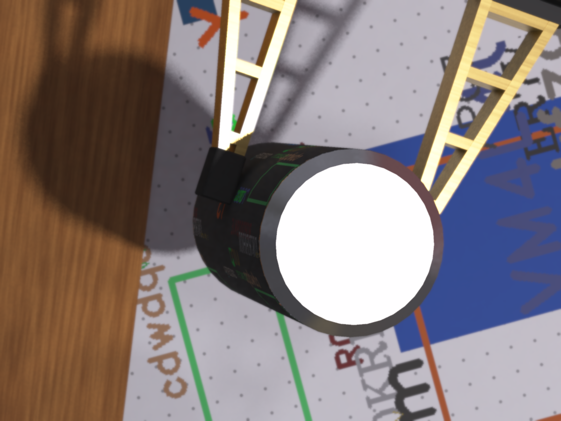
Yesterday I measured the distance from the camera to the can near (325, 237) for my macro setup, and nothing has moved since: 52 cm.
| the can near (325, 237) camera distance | 52 cm |
